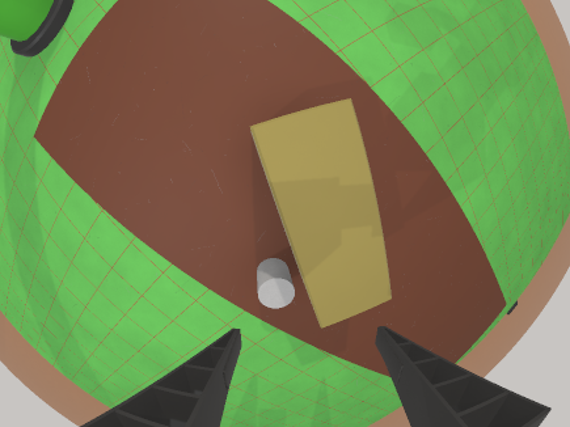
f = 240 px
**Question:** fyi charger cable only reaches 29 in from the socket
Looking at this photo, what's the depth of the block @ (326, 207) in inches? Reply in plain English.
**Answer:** Close to 4.8 in.

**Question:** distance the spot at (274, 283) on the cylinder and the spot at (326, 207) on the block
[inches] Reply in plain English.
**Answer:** Around 3.2 in.

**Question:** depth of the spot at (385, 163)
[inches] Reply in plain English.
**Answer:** I'd say 7.7 in.

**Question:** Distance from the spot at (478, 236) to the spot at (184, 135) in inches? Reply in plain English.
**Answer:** That's roughly 13.3 in.

